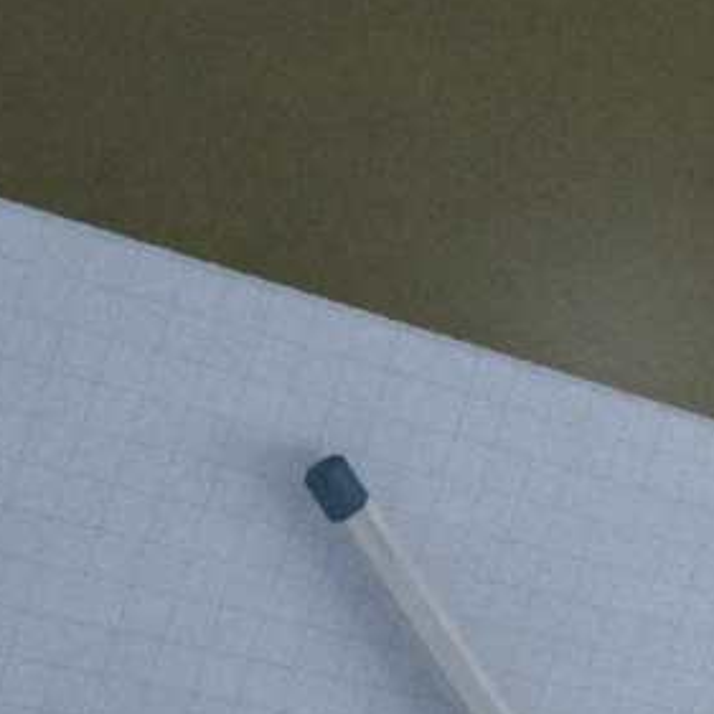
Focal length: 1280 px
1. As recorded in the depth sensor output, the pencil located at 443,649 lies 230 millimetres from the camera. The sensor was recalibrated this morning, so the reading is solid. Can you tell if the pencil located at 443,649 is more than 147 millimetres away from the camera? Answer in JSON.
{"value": true}
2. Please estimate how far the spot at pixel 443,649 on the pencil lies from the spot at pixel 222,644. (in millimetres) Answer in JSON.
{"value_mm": 39}
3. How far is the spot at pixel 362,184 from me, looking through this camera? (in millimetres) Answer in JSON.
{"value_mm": 803}
